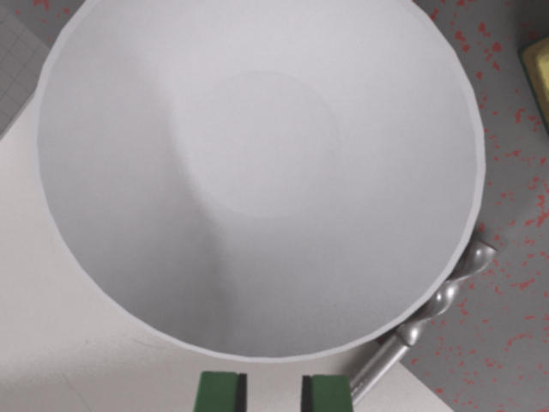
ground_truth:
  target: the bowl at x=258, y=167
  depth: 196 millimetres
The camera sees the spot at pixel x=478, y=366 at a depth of 233 millimetres.
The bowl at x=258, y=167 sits 196 millimetres from the camera.
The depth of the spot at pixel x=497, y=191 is 195 millimetres.
